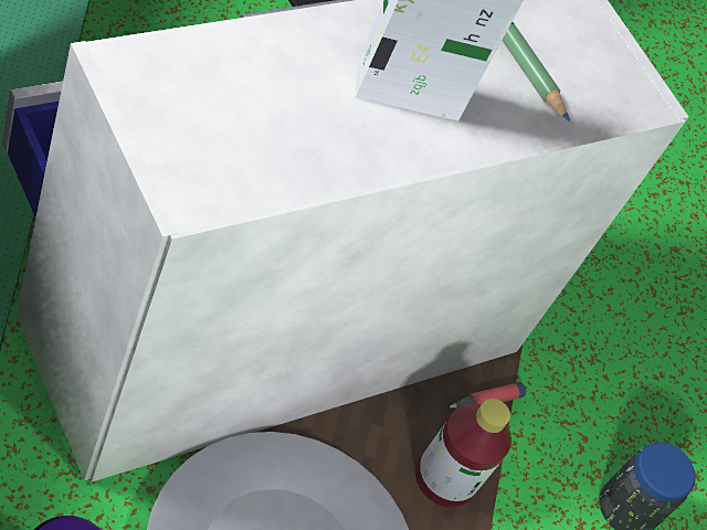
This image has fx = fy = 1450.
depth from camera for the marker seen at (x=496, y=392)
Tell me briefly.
About 155.2 cm.
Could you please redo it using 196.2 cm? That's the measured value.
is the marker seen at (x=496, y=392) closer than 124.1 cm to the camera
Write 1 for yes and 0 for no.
0
